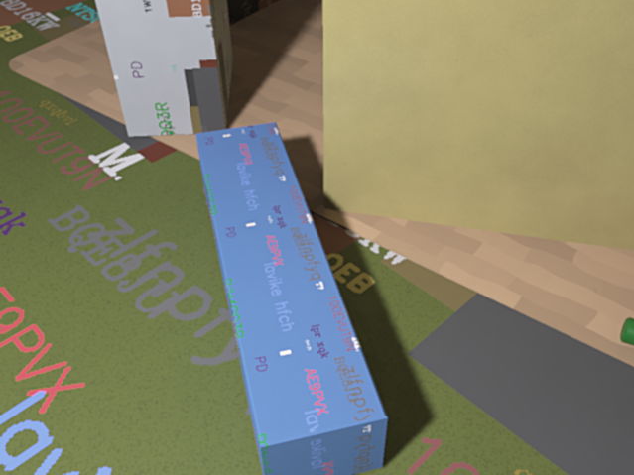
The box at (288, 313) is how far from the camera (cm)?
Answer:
Looks like 25.6 cm.
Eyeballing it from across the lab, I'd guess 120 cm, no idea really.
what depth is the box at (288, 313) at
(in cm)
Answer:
Its depth is about 25.6 cm.
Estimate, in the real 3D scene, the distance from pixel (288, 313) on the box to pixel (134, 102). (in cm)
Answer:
The distance is about 20.1 cm.
